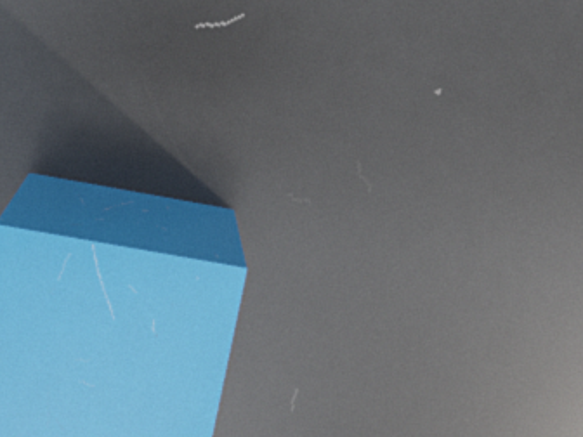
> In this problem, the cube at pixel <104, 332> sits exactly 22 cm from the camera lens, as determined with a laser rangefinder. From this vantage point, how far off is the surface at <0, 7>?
25.2 cm
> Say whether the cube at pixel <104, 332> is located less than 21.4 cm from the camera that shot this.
No
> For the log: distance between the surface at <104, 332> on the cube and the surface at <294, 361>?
7.5 cm
